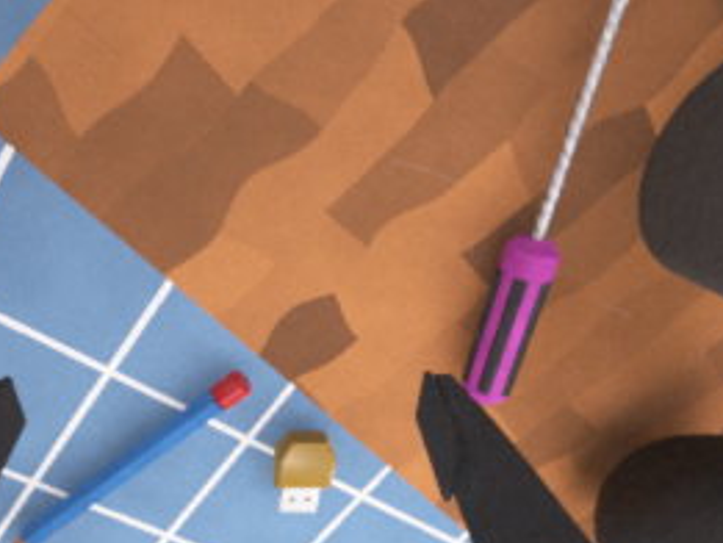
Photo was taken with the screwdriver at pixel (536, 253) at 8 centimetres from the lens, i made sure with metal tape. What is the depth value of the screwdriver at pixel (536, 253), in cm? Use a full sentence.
The distance from the camera to the screwdriver at pixel (536, 253) is 8 centimetres.
